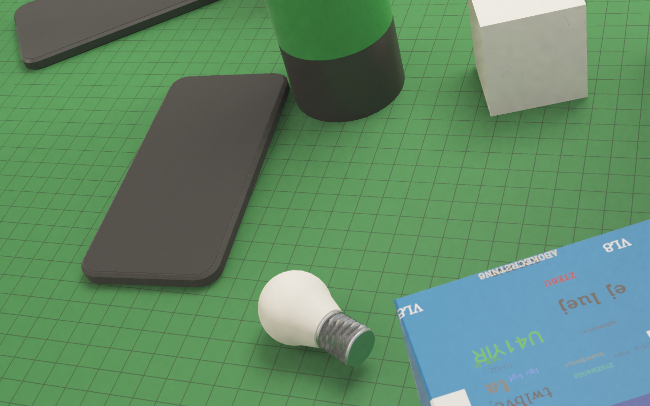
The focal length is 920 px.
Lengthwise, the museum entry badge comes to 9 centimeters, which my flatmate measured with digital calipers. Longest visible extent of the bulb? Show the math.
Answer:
Depth ≈ 35.7 cm
Endpoints: (268, 282), (355, 366)
Size in the image = √((355 - 268)² + (366 - 282)²) = 121 px
True size = depth × size in the image / focal length = 35.7 × 121 / 920 = 4.7 cm
